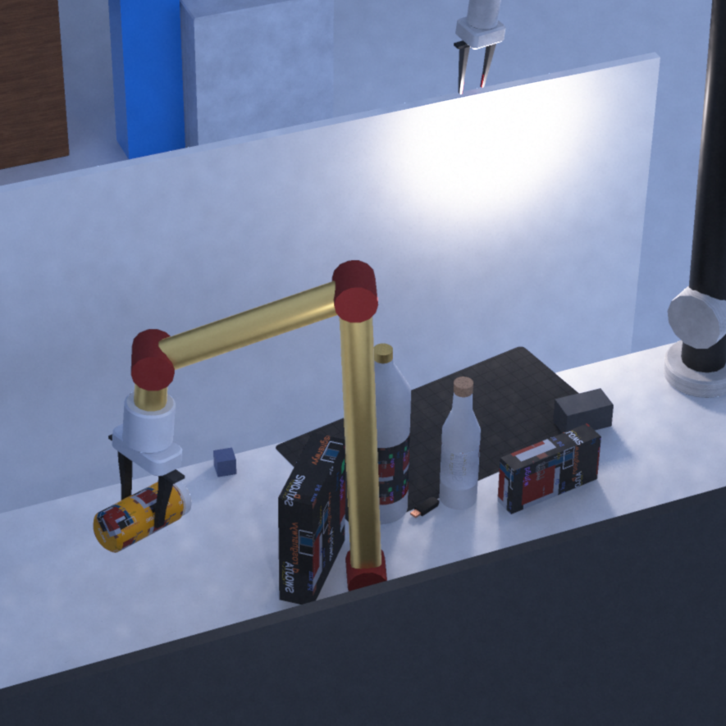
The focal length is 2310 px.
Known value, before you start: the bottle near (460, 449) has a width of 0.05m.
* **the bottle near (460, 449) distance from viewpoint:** 3.06m
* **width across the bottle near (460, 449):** 0.05m
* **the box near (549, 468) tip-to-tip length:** 0.15m
